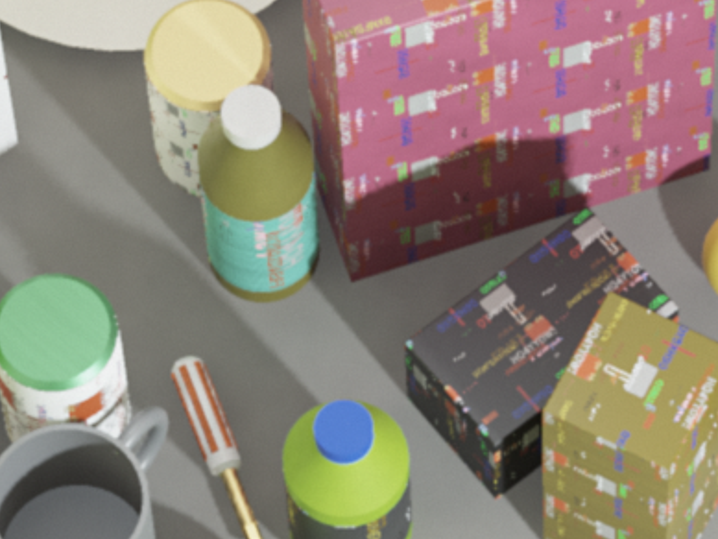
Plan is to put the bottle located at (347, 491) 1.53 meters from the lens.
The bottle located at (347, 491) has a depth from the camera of 3.78 meters.
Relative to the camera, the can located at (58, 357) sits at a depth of 3.8 meters.
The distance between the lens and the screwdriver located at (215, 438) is 3.89 meters.
